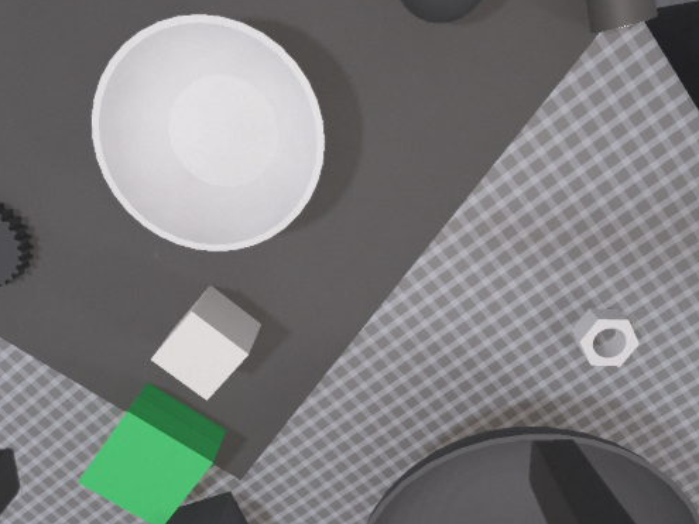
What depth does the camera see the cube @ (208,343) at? approx. 11.2 inches
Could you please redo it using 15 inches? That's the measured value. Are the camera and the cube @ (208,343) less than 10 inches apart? no
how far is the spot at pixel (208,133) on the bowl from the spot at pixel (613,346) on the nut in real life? approx. 12.2 inches
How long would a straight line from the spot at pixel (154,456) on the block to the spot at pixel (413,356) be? approx. 7.7 inches
